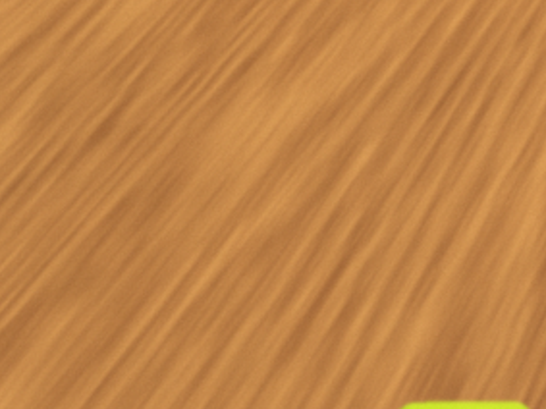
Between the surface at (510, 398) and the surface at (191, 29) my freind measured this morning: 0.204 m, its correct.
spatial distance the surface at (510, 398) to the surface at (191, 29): 0.204 m
